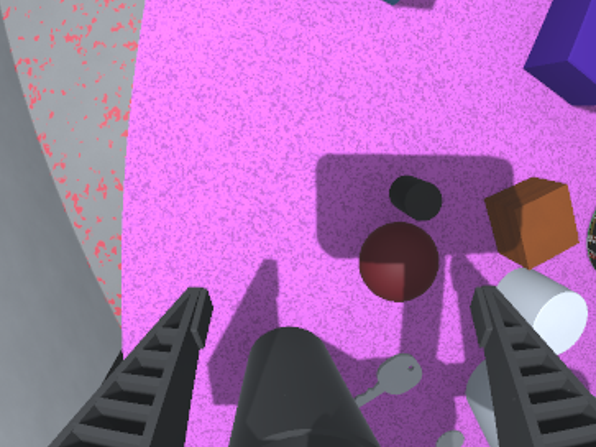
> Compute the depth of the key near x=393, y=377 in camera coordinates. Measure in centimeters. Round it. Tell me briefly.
Somewhere near 28cm.
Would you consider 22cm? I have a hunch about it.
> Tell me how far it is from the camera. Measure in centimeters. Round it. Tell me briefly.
28cm from the camera.
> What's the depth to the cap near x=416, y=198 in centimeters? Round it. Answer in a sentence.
I'd estimate 23cm.
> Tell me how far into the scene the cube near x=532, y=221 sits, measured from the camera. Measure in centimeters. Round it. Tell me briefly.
Approximately 23cm.
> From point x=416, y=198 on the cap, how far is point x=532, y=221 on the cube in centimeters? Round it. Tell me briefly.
7cm
